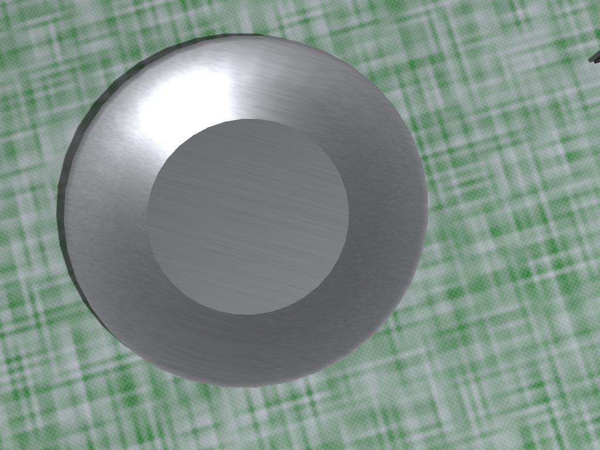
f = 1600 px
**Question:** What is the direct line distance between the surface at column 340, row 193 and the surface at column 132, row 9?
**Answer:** 0.15 m

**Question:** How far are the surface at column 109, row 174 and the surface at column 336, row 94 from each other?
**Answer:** 0.12 m

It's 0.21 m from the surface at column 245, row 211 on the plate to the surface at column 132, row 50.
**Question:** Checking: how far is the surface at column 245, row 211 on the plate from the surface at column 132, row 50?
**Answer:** 0.21 m

